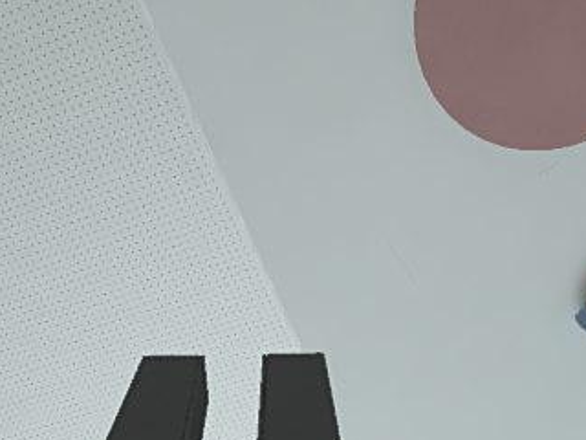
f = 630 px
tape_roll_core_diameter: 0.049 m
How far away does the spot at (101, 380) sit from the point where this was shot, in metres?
1.165 m
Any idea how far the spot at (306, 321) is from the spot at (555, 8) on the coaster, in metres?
0.151 m
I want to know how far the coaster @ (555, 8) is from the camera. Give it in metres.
0.207 m
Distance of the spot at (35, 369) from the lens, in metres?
1.162 m
